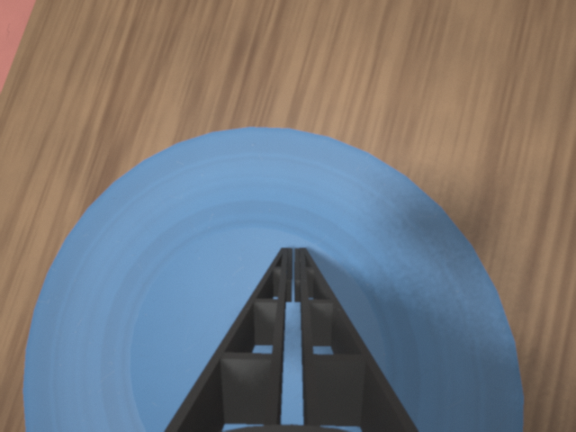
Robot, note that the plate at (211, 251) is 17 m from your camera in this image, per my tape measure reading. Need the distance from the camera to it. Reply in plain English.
That 17 m doesn't fit this picture. I'd estimate 17.4 cm.
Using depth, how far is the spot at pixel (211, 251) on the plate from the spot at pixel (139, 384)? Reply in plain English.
approx 8 cm
